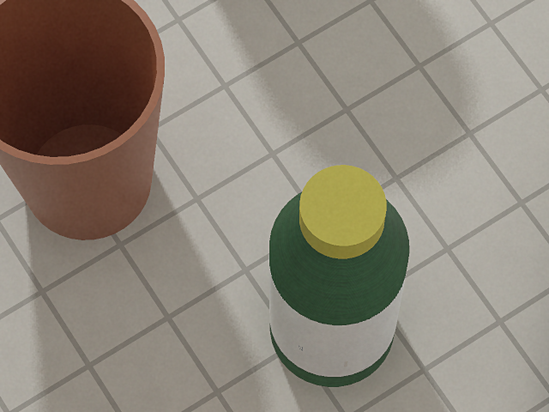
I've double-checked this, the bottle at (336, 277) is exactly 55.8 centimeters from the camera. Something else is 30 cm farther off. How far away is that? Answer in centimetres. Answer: 85.8 cm
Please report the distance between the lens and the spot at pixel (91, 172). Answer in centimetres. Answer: 58.6 cm
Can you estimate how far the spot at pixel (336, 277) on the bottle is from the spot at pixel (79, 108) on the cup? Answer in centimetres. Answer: 14.5 cm
